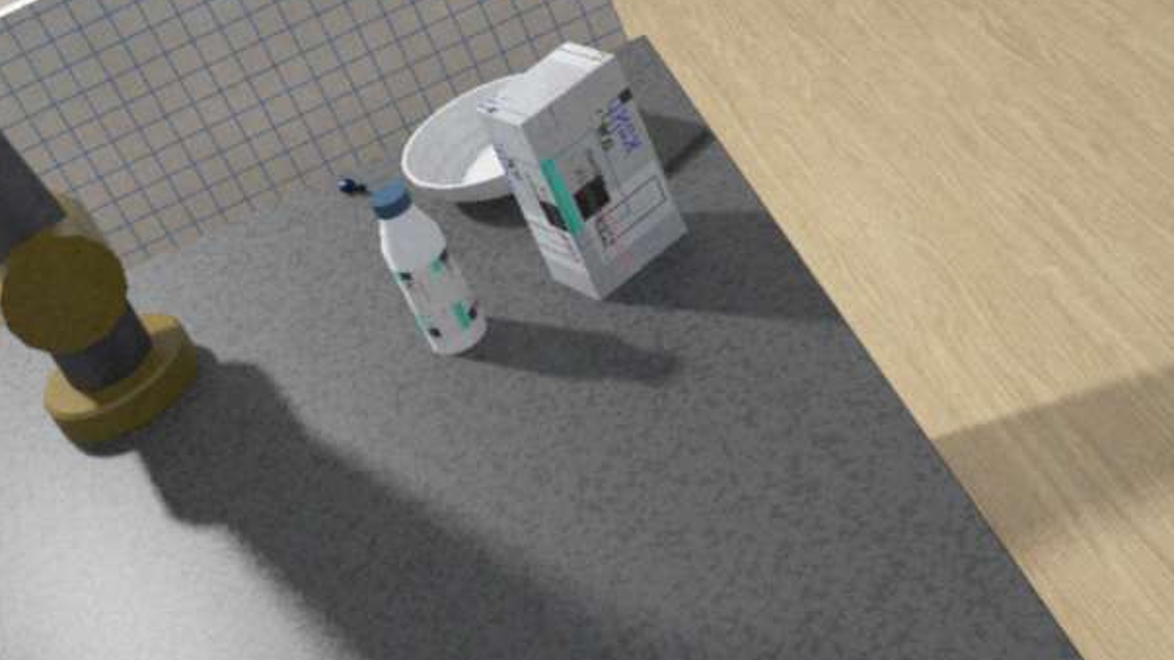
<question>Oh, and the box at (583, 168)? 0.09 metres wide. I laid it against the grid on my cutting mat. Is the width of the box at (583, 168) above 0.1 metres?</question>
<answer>no</answer>
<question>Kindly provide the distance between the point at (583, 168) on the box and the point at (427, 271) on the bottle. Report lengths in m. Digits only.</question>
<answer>0.12</answer>
